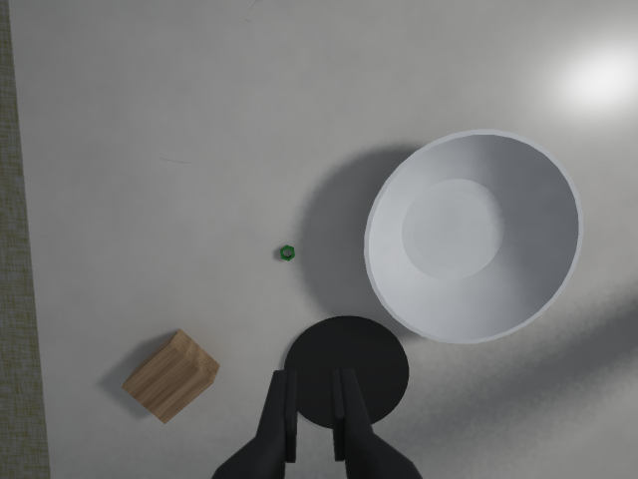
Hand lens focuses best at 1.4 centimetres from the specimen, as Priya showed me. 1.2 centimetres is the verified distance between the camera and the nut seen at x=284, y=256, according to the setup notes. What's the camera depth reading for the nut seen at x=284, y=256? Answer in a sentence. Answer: That 1.2 centimetres doesn't fit this picture. I'd estimate 28.2 centimetres.
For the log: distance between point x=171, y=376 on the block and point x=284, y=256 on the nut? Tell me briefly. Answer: Roughly 11.6 centimetres.
